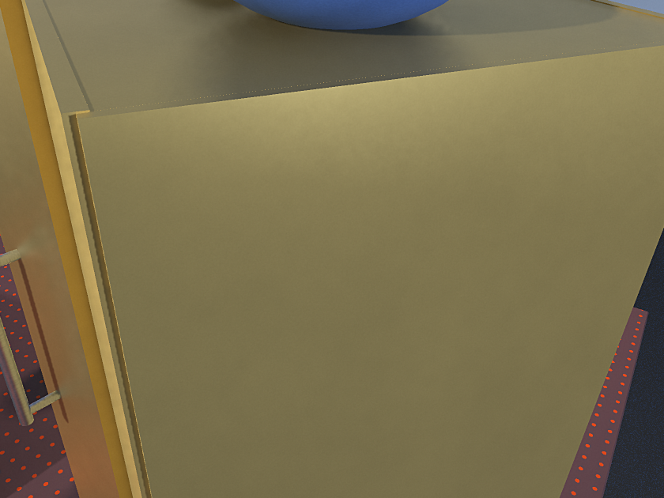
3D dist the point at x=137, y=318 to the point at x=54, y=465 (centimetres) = 64.9
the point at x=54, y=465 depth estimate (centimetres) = 70.8
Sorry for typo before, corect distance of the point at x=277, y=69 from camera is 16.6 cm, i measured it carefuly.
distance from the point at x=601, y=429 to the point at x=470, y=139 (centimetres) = 71.5
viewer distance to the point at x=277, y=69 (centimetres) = 16.6
